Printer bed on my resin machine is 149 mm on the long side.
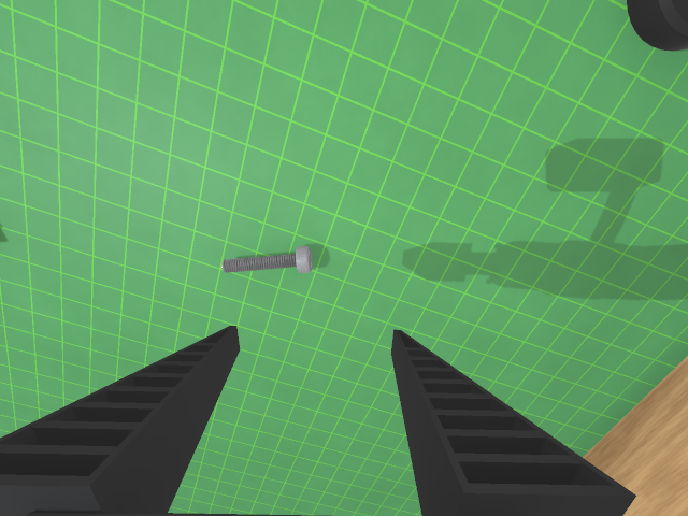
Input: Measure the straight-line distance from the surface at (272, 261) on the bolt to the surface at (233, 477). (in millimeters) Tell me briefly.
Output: I'd say 324 mm.
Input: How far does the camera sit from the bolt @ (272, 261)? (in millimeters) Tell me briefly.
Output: The depth is 213 mm.
